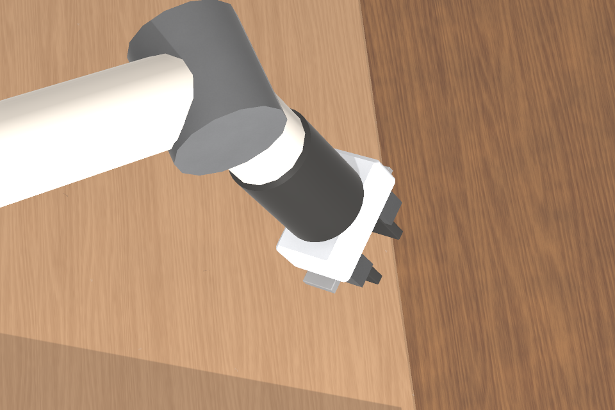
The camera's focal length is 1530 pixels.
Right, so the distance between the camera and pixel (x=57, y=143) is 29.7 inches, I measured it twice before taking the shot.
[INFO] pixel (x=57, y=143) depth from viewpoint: 29.7 inches
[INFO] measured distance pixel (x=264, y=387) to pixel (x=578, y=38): 40.1 inches
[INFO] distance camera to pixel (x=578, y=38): 84 inches
